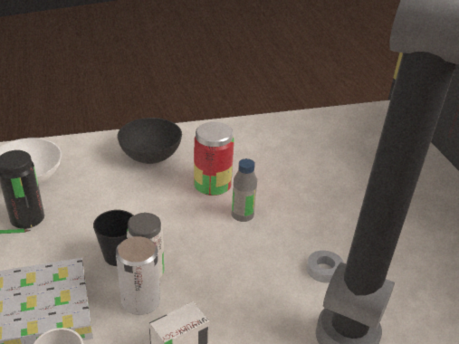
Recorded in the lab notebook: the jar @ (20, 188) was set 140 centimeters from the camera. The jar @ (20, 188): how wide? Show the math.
Depth ~ 140.0 cm, as given
Endpoints: (3, 193), (38, 184)
Size in the image = sqrt((38 - 3)**2 + (193 - 184)**2) = 36 px
Focal length ~ 570 px
Real size = depth * size in the image / focal length = 140.0 * 36 / 570 = 8.8 cm
